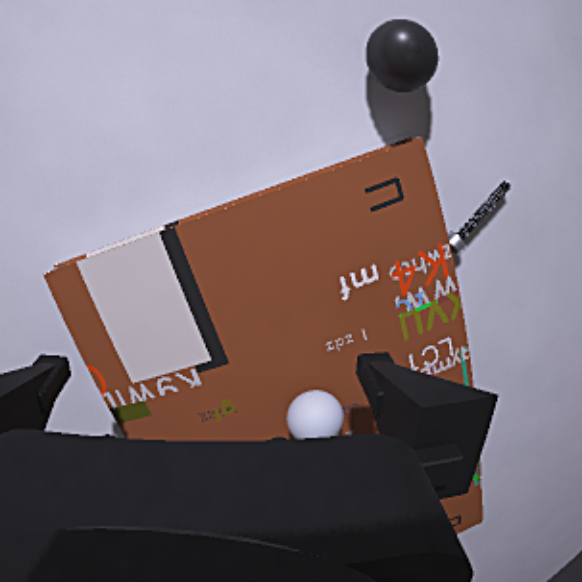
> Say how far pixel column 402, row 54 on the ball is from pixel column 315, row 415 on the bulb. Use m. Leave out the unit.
0.131
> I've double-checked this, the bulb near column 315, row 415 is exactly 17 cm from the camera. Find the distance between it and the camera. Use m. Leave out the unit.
0.17
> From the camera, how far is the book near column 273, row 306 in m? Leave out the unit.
0.174
